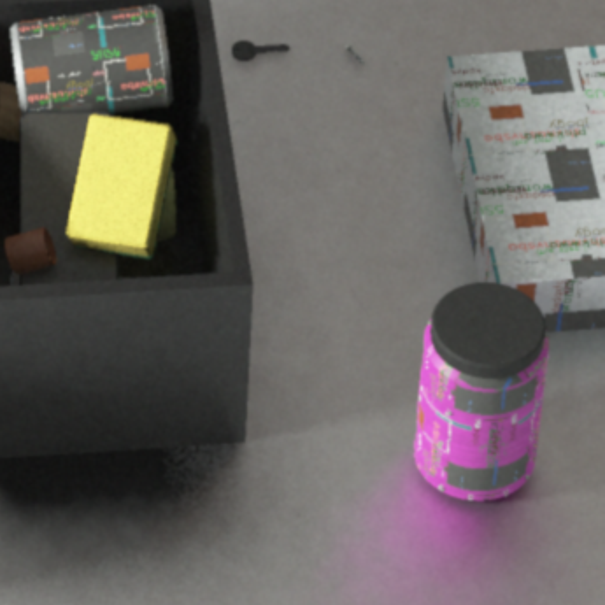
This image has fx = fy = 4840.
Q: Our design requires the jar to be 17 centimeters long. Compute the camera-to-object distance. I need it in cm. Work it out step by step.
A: Real span ≈ 16.1 cm
Endpoints: (472, 499), (491, 282)
Apparent span = √((491 - 472)² + (499 - 282)²) = 218 px
Distance from the camera = focal length · real span / apparent span = 4840 · 16.1 / 218 = 357.4 cm
